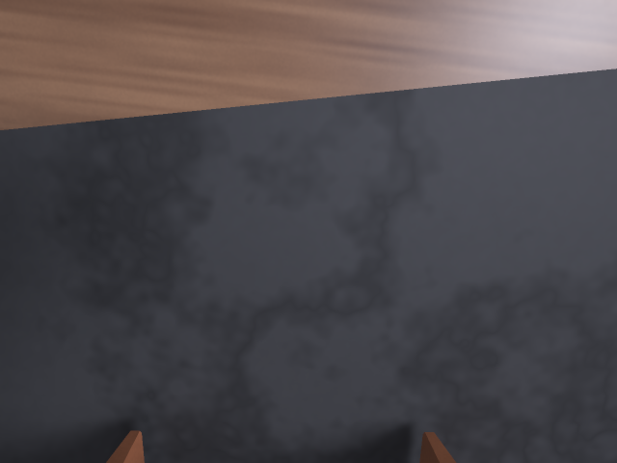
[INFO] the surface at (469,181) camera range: 10.9 cm.
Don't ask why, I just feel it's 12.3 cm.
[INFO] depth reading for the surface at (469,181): 10.9 cm.
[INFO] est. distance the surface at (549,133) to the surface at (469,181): 2.2 cm.
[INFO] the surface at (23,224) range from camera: 10.8 cm.
